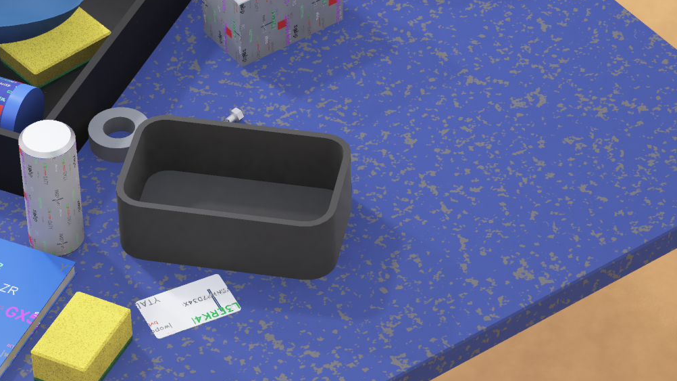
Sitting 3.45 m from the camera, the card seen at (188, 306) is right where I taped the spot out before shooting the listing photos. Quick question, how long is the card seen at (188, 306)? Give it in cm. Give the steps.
Distance = 345.0 cm, as given
Opposite edges: (146, 321), (229, 291)
Span in pixels = sqrt((229 - 146)**2 + (321 - 291)**2) = 88 px
Focal length ~ 3180 px
Physical span = distance * span in pixels / focal length = 345.0 * 88 / 3180 = 9.5 cm
